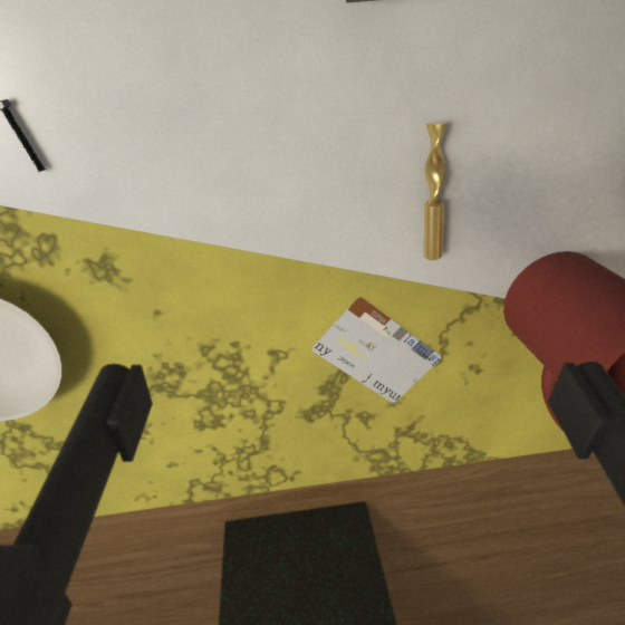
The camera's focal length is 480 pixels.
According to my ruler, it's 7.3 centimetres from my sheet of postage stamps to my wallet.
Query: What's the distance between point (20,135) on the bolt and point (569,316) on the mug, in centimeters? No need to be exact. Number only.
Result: 32
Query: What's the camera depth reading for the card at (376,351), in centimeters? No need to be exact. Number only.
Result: 35
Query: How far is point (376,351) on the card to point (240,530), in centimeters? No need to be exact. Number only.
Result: 152
